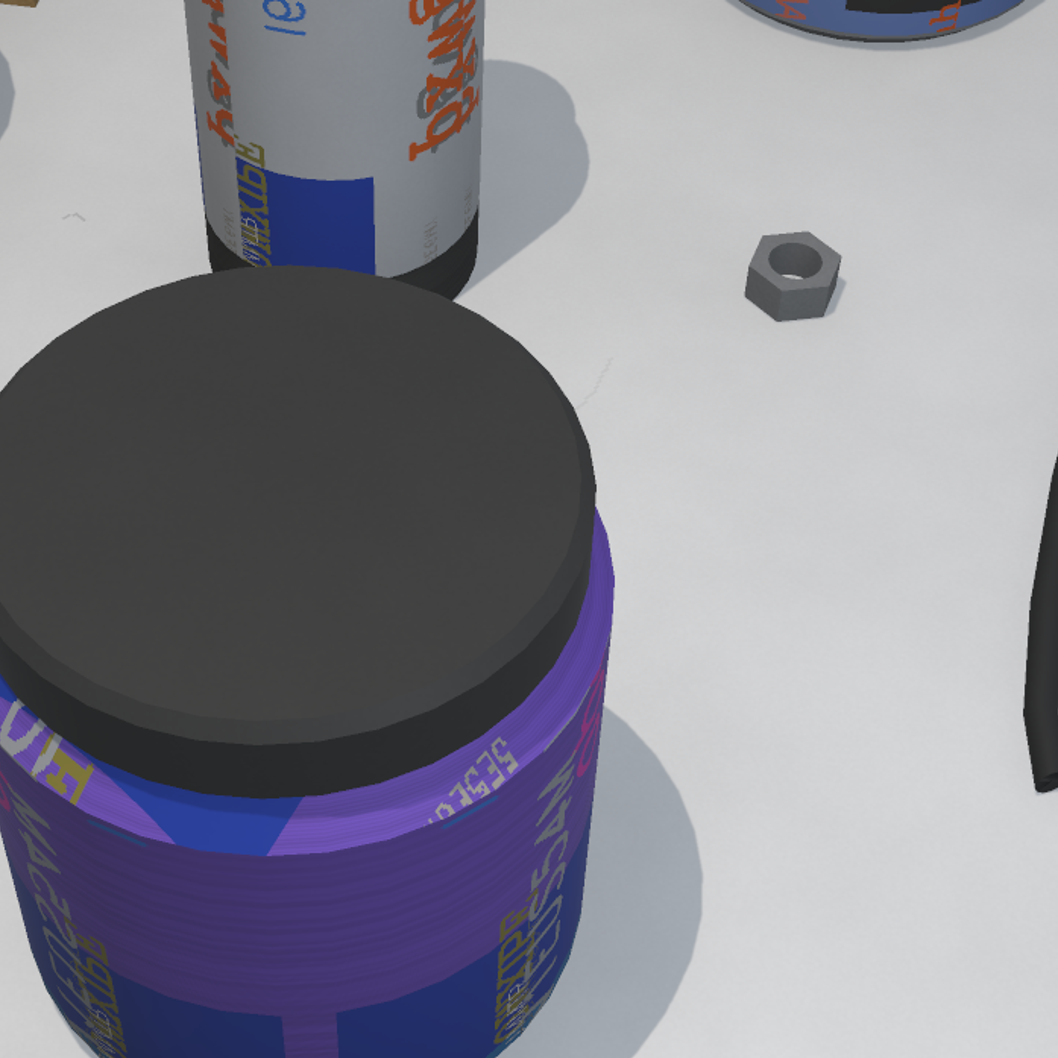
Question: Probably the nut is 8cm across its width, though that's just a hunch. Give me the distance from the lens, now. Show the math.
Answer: Physical size: about 1.7 cm
Edges: (748, 267), (835, 284)
Size in pixels = sqrt((835 - 748)^2 + (284 - 267)^2) = 89 px
Focal length: about 2250 px
Distance = focal length * physical size / size in pixels = 2250 * 1.7 / 89 = 43.0 cm
